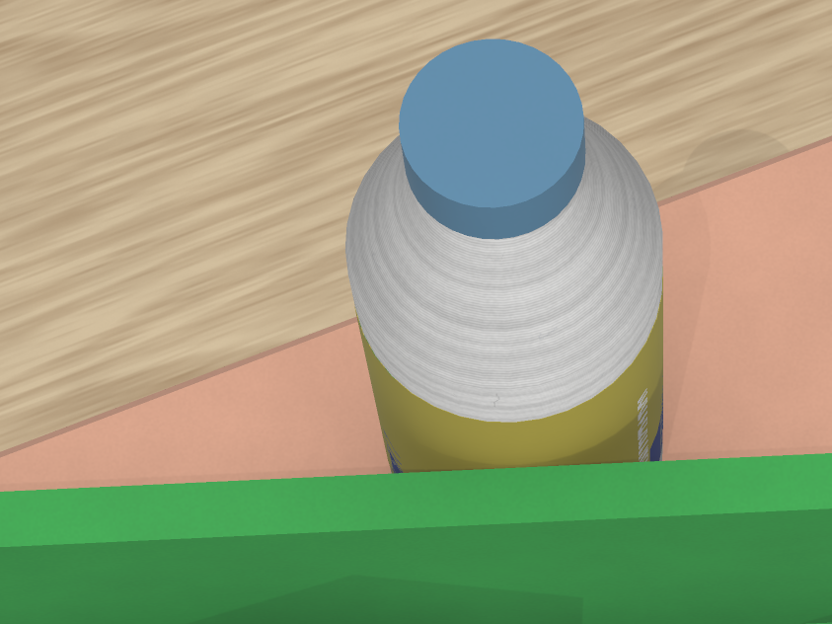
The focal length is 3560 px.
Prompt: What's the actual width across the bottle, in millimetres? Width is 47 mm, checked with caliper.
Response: 47 mm

